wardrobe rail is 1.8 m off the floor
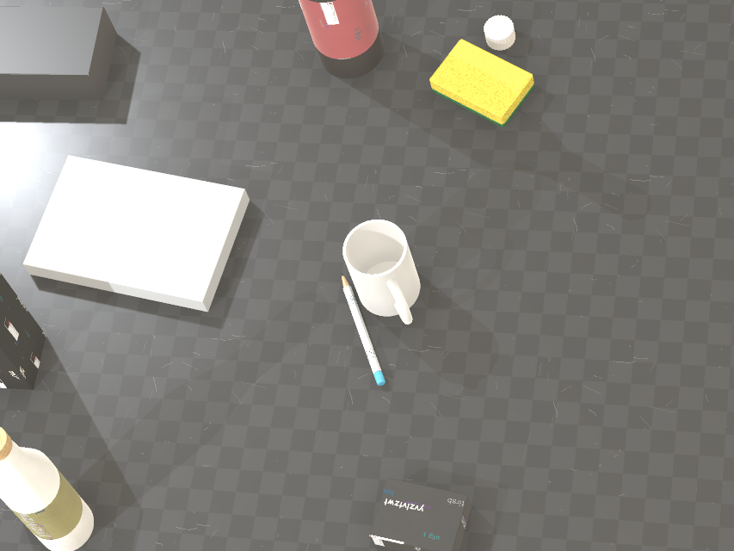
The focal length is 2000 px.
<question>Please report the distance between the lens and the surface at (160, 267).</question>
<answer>2.17 m.</answer>
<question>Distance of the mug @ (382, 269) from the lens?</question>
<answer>2.15 m.</answer>
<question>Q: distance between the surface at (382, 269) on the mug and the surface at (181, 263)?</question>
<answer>0.22 m.</answer>
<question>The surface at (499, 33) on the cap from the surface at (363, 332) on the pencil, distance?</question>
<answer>0.39 m.</answer>
